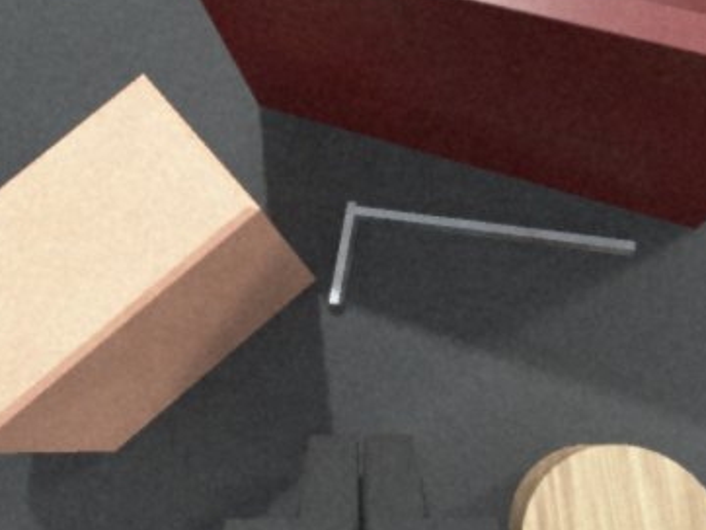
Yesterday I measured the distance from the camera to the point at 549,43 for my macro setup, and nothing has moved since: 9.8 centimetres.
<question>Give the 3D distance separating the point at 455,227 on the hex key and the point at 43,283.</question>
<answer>7.8 centimetres</answer>
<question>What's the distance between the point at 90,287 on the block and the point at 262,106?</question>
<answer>7.1 centimetres</answer>
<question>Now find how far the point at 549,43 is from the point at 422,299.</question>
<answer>6.1 centimetres</answer>
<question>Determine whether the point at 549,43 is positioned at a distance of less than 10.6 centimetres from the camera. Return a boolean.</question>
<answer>true</answer>
